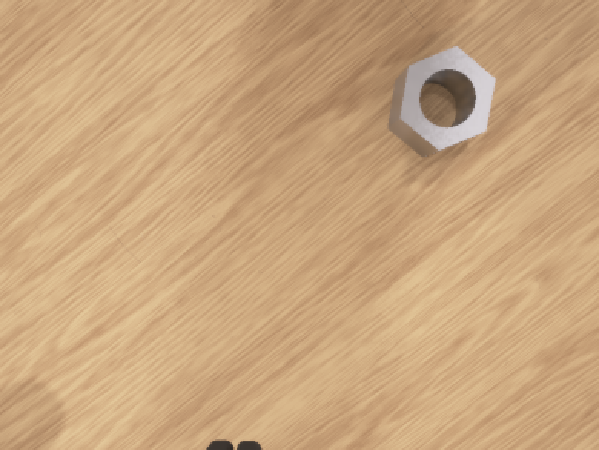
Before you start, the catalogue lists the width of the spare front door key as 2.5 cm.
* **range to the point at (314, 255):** 23.9 cm
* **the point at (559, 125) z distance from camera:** 25.2 cm
